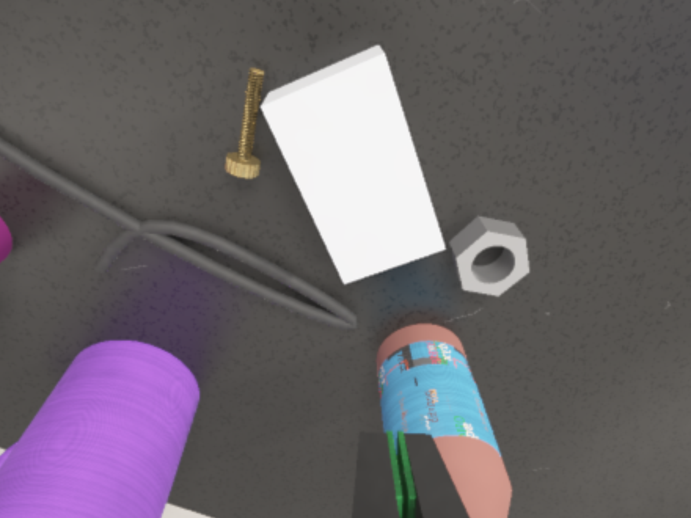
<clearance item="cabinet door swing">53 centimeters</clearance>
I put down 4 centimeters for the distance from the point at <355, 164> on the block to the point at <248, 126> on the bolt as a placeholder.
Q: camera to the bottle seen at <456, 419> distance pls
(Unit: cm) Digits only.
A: 20
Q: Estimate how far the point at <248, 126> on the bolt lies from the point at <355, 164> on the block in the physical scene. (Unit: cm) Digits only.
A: 5
